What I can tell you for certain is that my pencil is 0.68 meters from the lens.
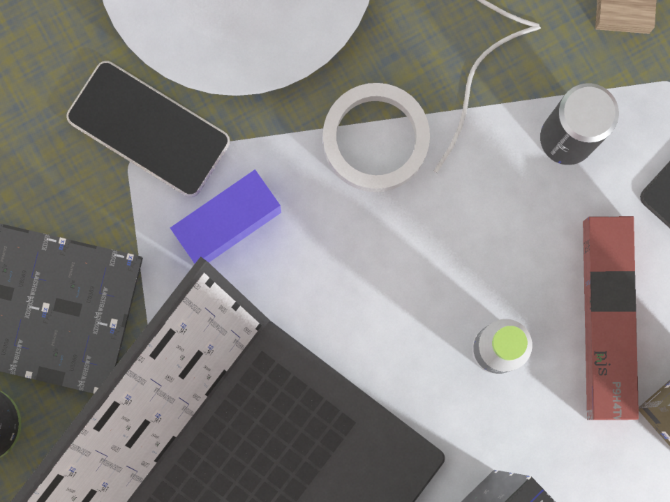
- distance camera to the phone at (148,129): 1.63 meters
